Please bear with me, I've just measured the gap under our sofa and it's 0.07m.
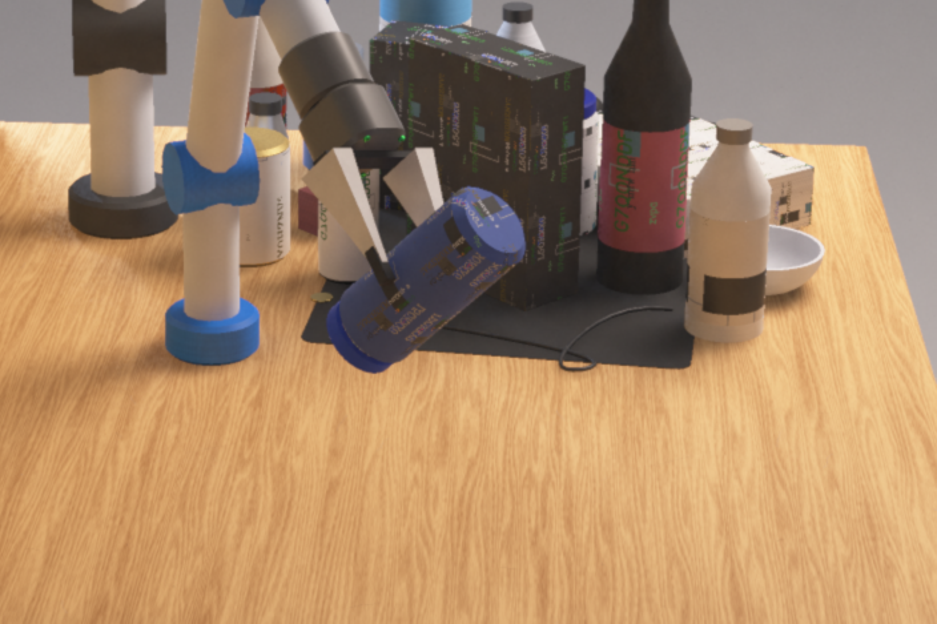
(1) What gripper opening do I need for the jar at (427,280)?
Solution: 0.06m
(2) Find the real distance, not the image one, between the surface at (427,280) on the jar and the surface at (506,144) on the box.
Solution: 0.57m
